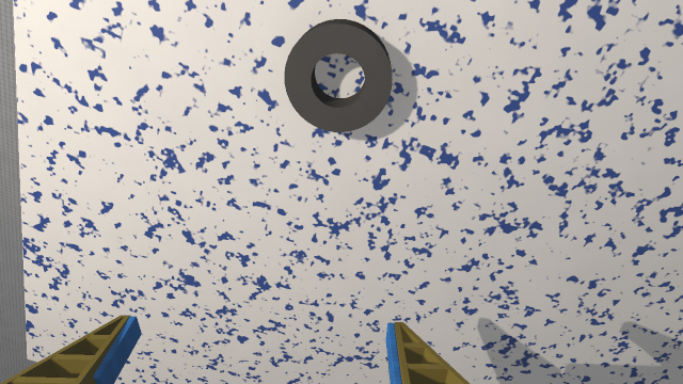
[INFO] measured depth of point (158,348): 405 mm
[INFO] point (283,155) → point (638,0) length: 229 mm
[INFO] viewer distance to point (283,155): 289 mm
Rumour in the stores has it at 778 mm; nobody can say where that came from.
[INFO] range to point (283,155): 289 mm
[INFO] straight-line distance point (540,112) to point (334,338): 259 mm
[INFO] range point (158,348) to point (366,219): 258 mm
